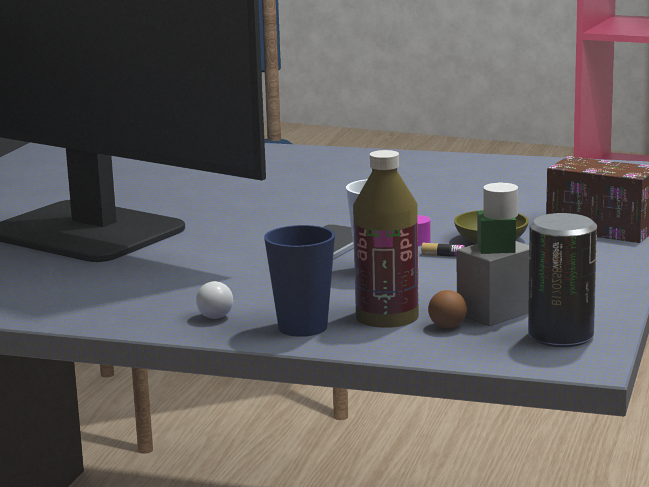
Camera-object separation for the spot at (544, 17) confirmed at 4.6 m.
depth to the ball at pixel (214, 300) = 1.5 m
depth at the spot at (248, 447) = 2.7 m
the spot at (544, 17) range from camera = 4.6 m
